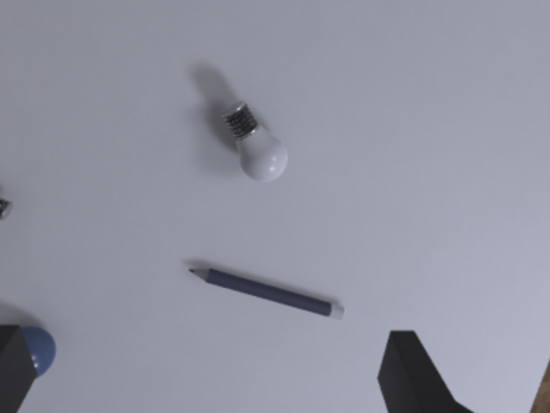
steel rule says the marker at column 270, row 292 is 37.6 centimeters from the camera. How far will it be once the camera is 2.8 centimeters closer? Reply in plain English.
It works out to 34.8 centimeters.
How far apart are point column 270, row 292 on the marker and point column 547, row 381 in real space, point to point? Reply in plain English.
From point column 270, row 292 on the marker to point column 547, row 381 it is 214.4 centimeters.
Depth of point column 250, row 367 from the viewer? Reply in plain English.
Relative to the camera, point column 250, row 367 sits at a depth of 44.4 centimeters.
